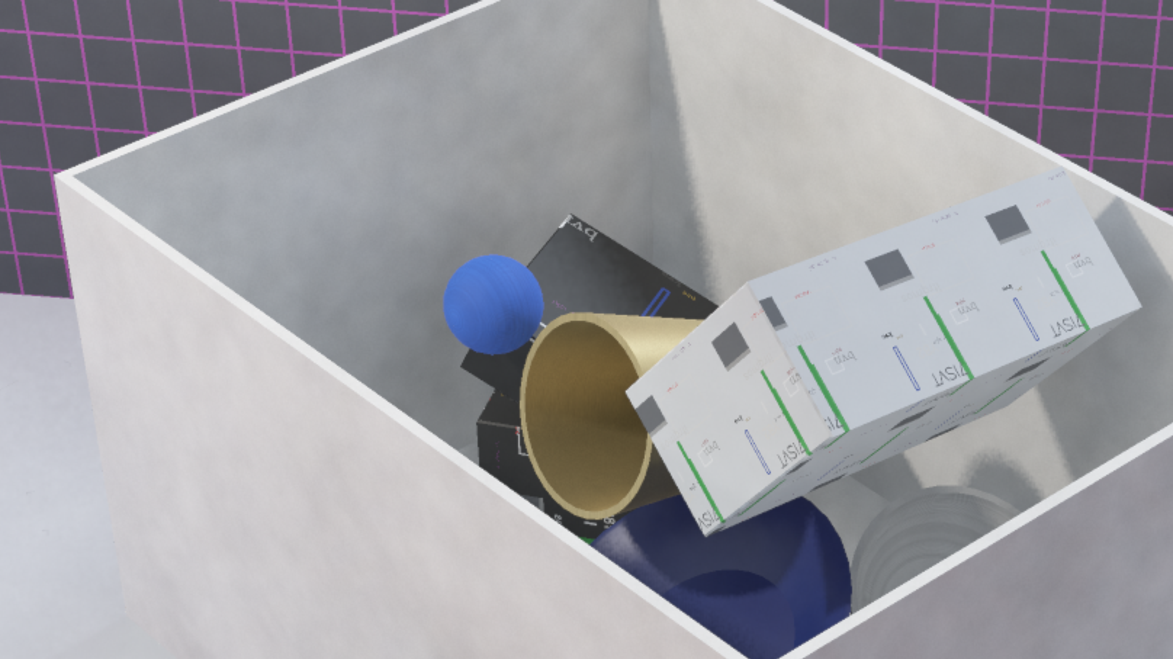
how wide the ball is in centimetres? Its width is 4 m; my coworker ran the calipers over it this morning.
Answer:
4 m can't be right. It looks like about 4 cm.
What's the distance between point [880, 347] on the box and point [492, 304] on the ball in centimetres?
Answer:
20 cm
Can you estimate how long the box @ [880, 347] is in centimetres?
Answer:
19 cm
